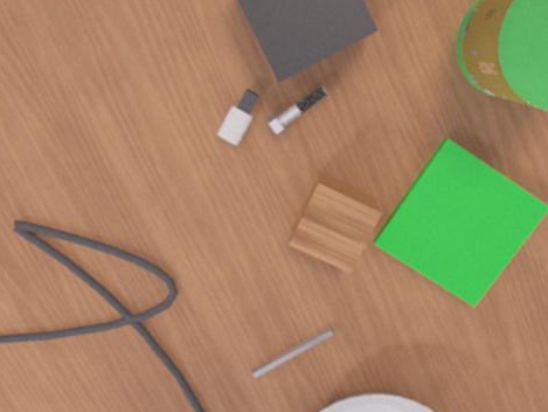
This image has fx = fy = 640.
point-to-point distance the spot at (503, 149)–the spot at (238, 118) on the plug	157 mm
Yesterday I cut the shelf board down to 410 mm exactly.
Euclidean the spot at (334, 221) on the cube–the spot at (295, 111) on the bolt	68 mm
